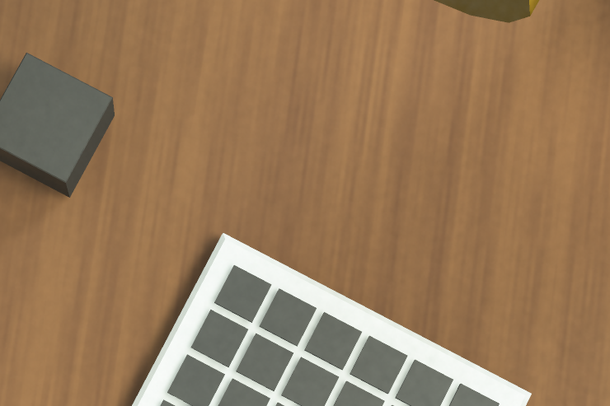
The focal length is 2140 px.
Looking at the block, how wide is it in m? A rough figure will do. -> 0.04 metres
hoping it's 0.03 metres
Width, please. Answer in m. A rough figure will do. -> 0.04 metres
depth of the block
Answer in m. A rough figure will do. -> 0.8 metres
